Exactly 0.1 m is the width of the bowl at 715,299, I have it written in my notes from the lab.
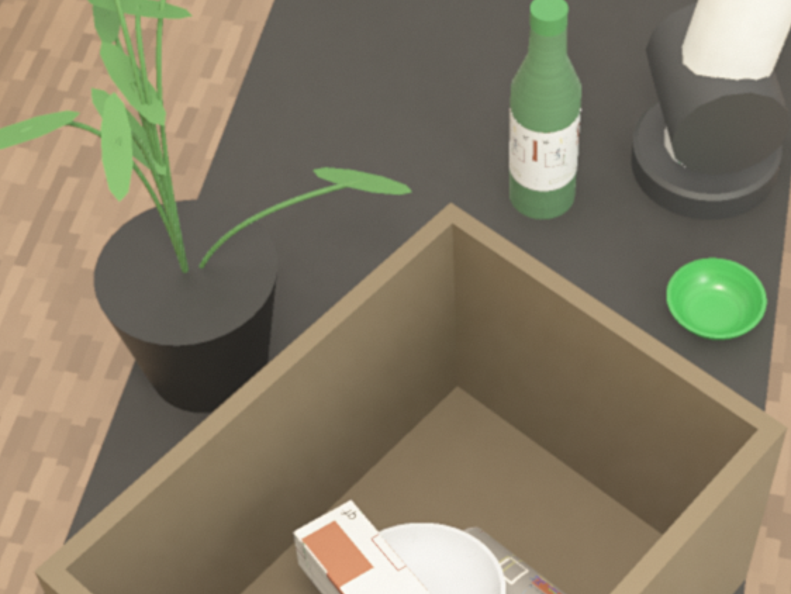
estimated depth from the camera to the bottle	1.66 m
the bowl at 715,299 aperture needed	0.1 m
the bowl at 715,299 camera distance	1.72 m
